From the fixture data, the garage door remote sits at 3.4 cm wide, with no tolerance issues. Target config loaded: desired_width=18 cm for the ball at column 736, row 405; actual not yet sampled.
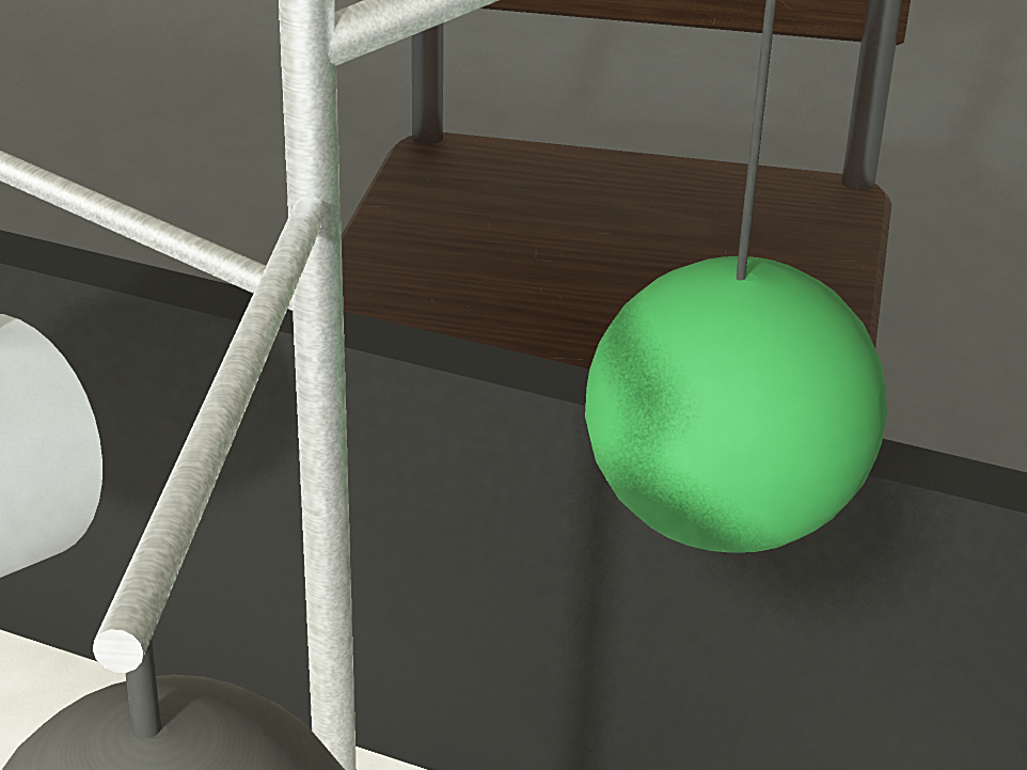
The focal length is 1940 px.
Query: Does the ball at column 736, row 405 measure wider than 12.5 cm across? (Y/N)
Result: N.
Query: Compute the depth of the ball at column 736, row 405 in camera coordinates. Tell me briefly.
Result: Depth: 40.6 cm.
